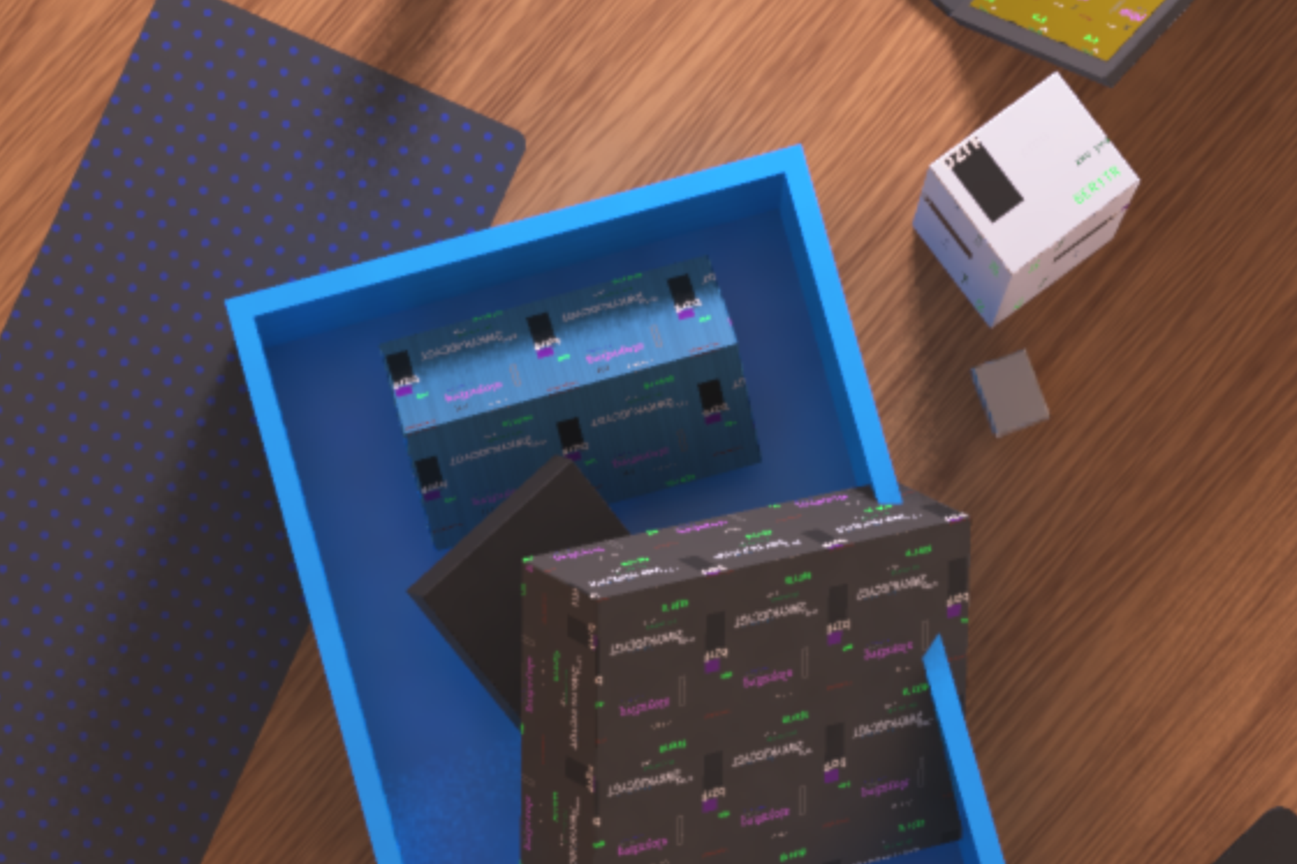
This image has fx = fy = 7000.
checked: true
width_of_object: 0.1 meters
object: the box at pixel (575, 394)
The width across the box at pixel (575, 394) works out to 0.1 meters.
